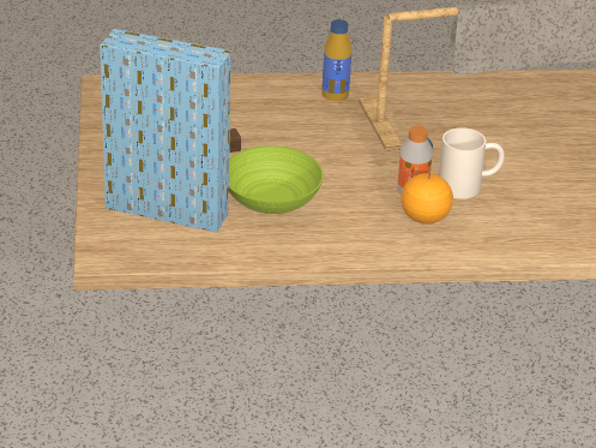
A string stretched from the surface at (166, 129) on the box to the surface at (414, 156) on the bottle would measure 0.41 m.
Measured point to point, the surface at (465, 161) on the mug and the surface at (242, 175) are 0.36 m apart.
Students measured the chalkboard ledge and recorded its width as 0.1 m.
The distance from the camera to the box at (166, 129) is 2.56 m.
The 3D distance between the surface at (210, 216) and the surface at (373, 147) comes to 0.37 m.
